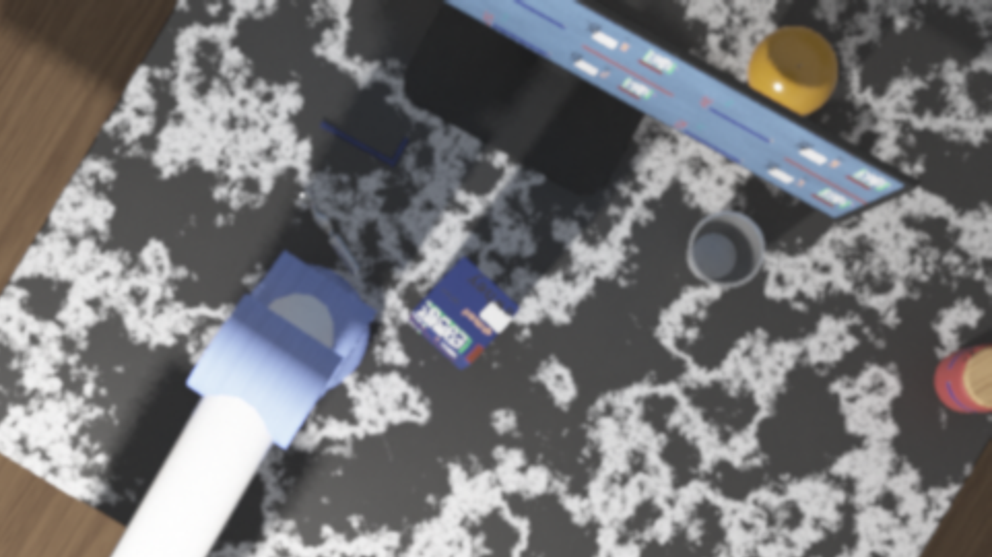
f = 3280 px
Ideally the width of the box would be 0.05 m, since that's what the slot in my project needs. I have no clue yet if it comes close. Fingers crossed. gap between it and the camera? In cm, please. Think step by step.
Actual span ≈ 7.0 cm
Edges: (434, 287), (492, 340)
Span in the image = √((492 − 434)² + (340 − 287)²) = 79 px
Distance = focal length × actual span / span in the image = 3280 × 7.0 / 79 = 290.6 cm
